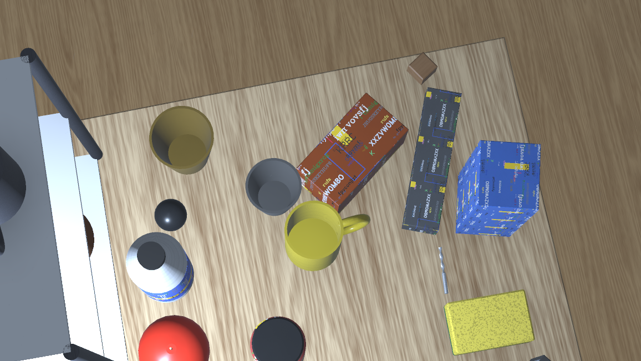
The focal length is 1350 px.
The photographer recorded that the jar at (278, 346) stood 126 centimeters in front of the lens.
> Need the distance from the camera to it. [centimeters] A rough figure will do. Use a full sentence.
Along the camera's viewing axis, the jar at (278, 346) is 126 centimeters out.
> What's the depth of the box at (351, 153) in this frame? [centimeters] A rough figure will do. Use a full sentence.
The distance between the lens and the box at (351, 153) is 135 centimeters.
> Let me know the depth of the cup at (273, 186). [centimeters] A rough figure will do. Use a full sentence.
The camera is separated from the cup at (273, 186) by 140 centimeters.
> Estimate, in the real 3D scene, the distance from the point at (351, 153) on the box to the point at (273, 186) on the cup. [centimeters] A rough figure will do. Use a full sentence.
In the real scene, the point at (351, 153) on the box and the point at (273, 186) on the cup are separated by 10 centimeters, point to point.
